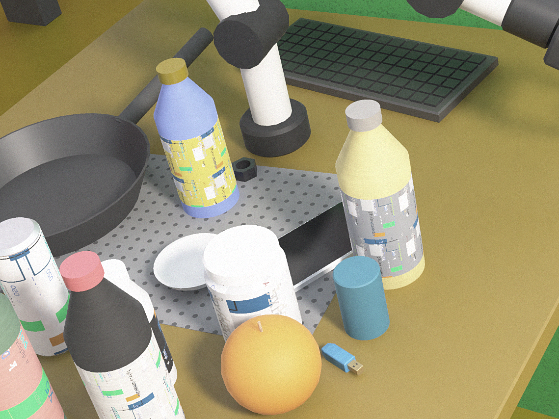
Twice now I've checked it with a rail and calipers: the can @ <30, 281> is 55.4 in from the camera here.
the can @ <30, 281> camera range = 55.4 in
